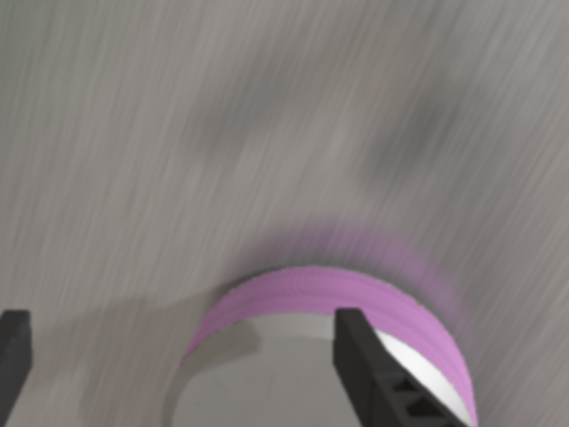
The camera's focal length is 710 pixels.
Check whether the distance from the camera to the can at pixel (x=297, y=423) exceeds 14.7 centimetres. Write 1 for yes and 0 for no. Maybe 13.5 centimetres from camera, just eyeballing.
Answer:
1
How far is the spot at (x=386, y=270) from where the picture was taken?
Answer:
20.4 centimetres
